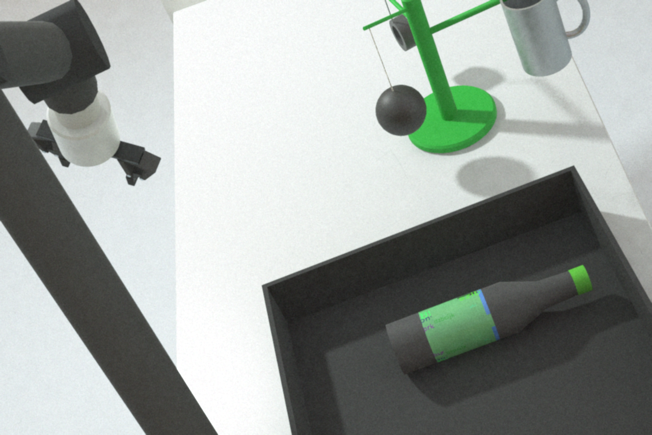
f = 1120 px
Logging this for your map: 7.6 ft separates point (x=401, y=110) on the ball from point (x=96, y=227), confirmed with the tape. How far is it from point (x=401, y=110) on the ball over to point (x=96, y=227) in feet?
7.6

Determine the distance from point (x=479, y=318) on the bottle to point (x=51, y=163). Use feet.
9.9

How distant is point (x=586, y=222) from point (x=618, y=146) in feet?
5.6

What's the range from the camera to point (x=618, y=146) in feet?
11.2

